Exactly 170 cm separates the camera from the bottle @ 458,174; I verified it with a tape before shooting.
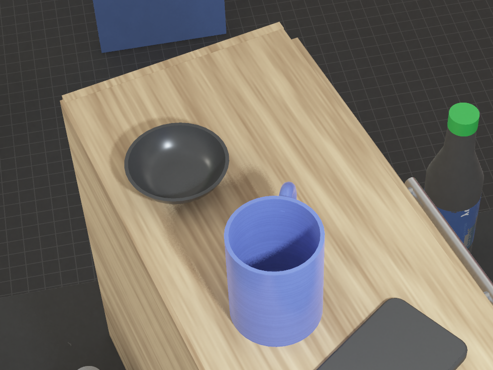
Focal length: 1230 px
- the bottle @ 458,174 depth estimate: 170 cm.
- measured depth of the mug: 123 cm.
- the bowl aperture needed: 11 cm.
